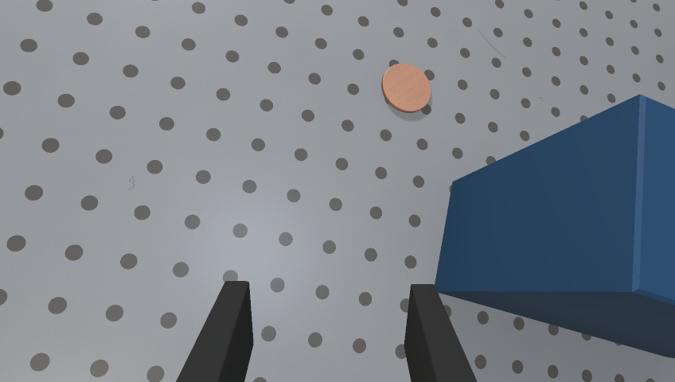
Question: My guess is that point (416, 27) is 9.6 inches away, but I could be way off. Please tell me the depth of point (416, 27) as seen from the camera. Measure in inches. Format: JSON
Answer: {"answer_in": 7.2}

